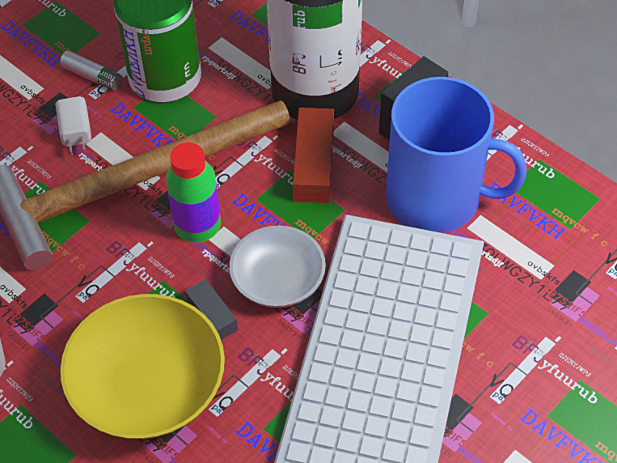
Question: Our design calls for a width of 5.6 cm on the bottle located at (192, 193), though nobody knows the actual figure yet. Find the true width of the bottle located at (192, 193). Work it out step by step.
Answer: Distance from the camera ≈ 107.0 cm
Edge pixels: (168, 195), (216, 189)
Apparent span = √((216 − 168)² + (195 − 189)²) = 48 px
Focal length ≈ 1210 px
Real span = distance from the camera × apparent span ÷ focal length = 107.0 × 48 ÷ 1210 = 4.2 cm
